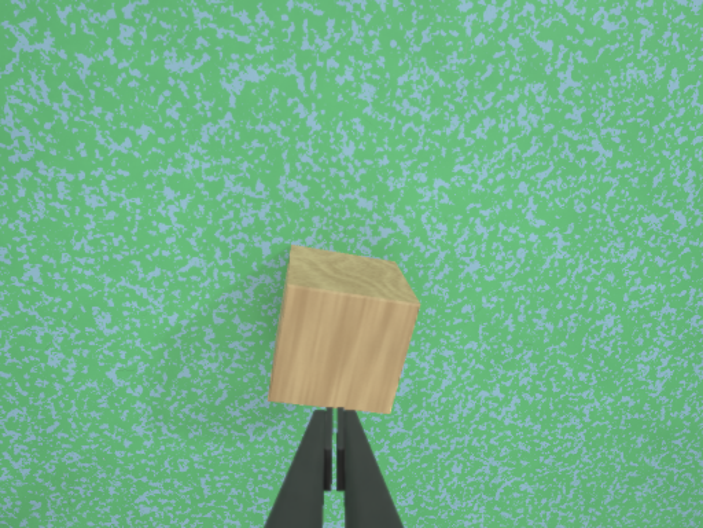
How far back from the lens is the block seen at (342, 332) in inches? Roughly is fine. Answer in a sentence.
That's 6 inches.
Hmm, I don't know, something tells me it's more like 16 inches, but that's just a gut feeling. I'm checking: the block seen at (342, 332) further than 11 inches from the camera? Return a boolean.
False
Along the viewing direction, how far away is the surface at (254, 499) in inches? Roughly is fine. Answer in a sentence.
I'd say 9 inches.
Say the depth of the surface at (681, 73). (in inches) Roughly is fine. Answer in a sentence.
The camera is 7 inches from the surface at (681, 73).
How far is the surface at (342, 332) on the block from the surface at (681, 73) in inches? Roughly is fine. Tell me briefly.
Around 7 inches, point to point.
